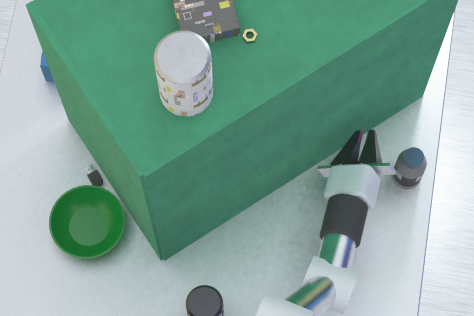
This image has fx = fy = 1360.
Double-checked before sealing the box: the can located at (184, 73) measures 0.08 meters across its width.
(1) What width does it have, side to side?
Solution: 0.08 meters.
